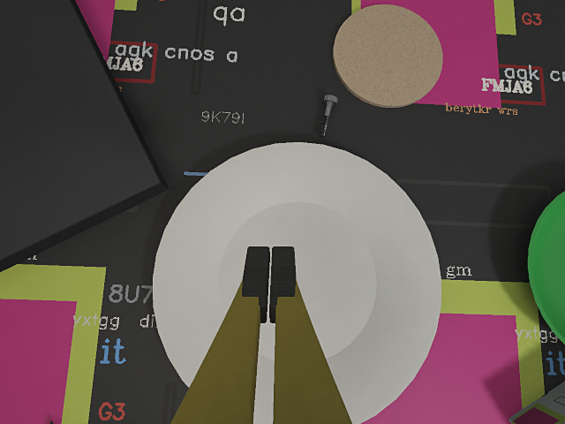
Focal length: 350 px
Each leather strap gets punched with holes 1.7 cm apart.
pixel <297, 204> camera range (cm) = 27.9
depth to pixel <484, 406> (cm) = 26.5
